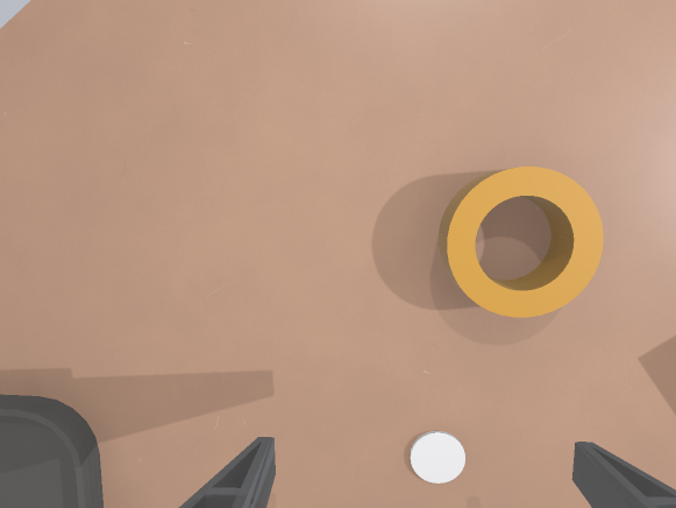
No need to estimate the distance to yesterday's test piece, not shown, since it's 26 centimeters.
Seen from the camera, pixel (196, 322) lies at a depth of 18 centimeters.
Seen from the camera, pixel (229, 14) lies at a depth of 17 centimeters.
